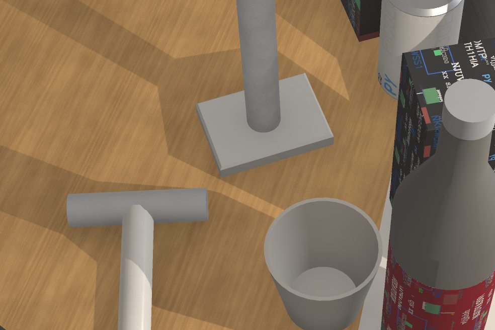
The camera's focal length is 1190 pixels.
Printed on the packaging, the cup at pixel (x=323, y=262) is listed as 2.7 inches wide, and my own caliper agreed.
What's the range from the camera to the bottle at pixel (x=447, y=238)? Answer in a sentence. The bottle at pixel (x=447, y=238) has a depth from the camera of 23.2 inches.
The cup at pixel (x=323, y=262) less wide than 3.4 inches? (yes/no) Yes
